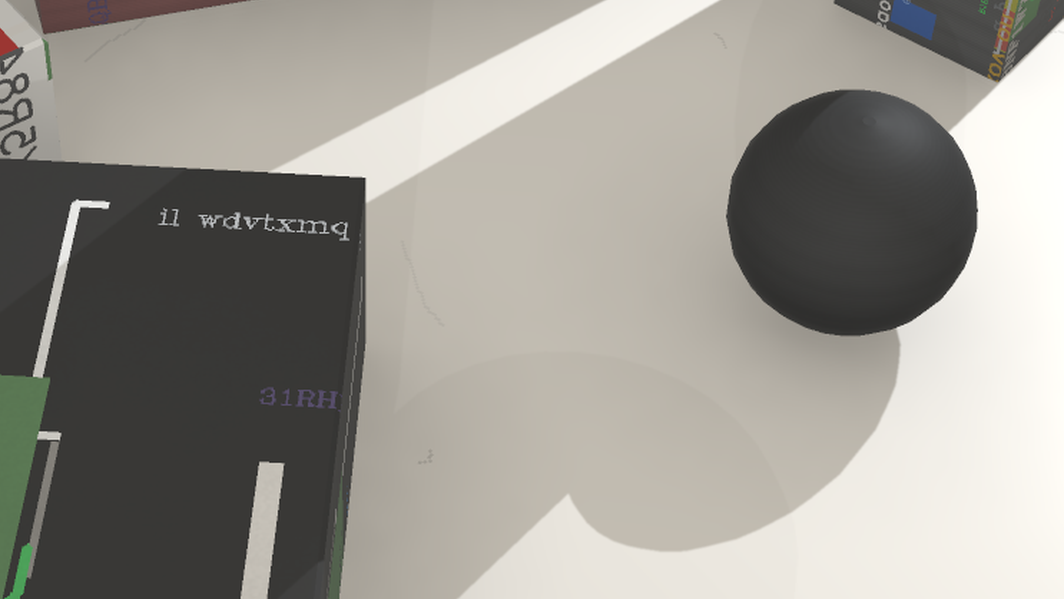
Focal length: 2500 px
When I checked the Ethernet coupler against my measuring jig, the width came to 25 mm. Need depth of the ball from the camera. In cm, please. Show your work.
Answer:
Physical size ≈ 4.1 cm
Edge pixels: (742, 157), (962, 267)
Size in the image = sqrt((962 - 742)^2 + (267 - 157)^2) = 246 px
Distance from the camera = focal length * physical size / size in the image = 2500 * 4.1 / 246 = 41.7 cm
